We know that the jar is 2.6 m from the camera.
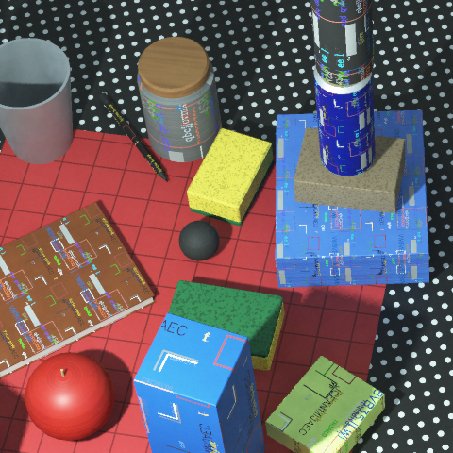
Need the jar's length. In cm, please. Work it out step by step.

Depth = 260.0 cm (given)
Endpoints: (168, 38), (192, 160)
Span in the image = sqrt((192 - 168)^2 + (160 - 38)^2) = 124 px
Focal length: about 1890 px
Real span = depth * span in the image / focal length = 260.0 * 124 / 1890 = 17.1 cm
